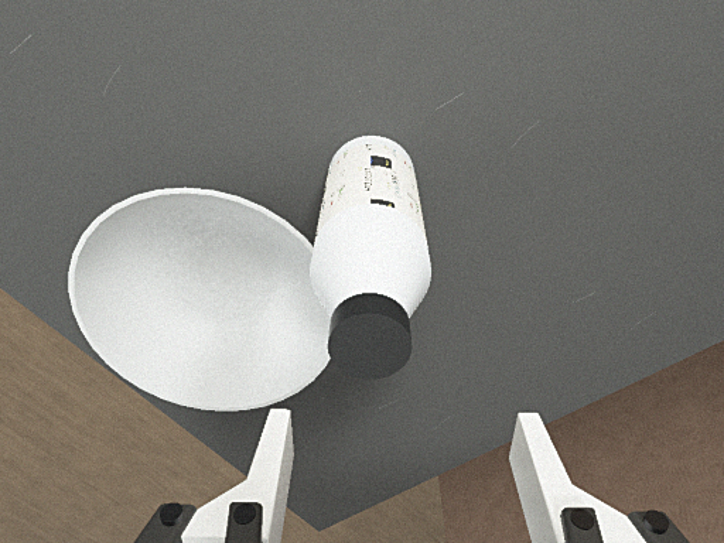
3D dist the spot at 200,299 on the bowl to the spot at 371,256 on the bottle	20.1 cm
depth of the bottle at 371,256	21.3 cm
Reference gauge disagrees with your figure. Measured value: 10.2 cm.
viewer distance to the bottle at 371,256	10.2 cm
